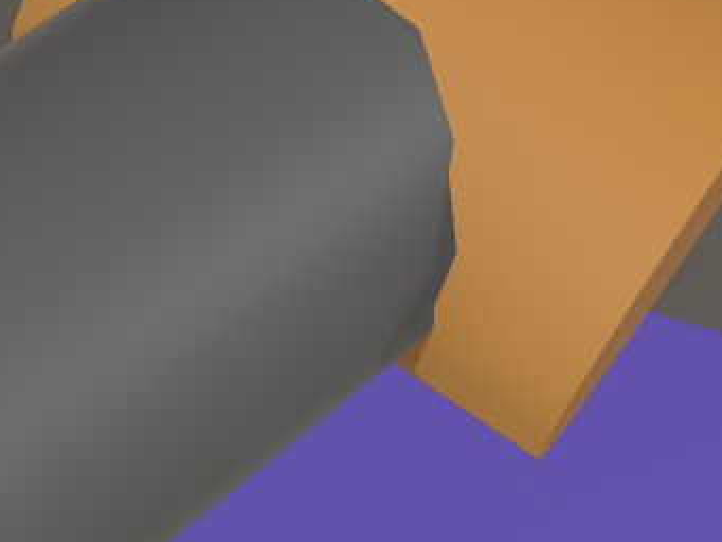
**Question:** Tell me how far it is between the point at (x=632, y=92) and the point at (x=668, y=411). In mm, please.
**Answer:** 543 mm.

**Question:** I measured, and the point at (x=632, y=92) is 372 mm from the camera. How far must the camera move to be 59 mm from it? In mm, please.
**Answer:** 313 mm.

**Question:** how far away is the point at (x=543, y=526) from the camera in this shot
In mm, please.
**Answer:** 856 mm.

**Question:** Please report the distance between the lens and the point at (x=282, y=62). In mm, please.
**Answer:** 366 mm.

